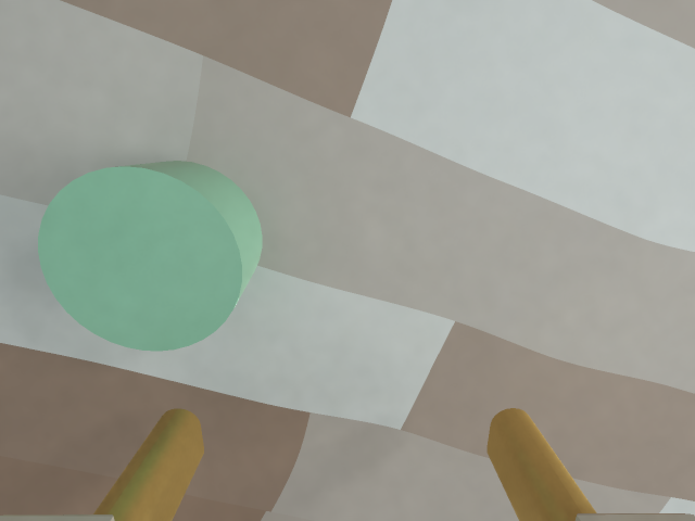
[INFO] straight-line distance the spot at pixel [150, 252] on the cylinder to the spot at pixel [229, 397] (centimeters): 6.8
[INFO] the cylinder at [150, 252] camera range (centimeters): 7.8
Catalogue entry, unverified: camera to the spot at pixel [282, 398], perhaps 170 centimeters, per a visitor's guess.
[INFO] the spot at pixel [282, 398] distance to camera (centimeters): 12.5
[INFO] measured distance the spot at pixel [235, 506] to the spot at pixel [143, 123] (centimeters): 14.2
